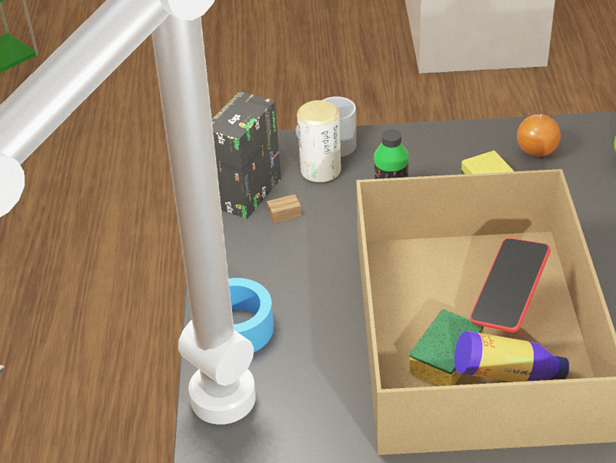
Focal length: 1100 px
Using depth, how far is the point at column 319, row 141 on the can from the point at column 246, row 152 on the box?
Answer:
It comes to 0.13 metres.
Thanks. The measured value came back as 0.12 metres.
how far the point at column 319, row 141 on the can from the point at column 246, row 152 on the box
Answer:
0.12 metres, as you mentioned.
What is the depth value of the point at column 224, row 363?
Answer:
The camera is 1.23 metres from the point at column 224, row 363.
